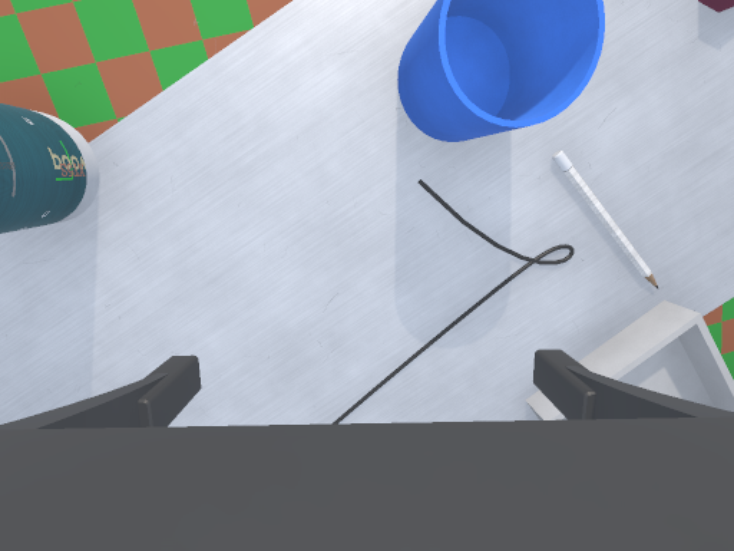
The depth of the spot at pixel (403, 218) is 11.3 inches.
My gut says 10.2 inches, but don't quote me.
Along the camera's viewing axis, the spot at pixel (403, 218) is 11.3 inches out.
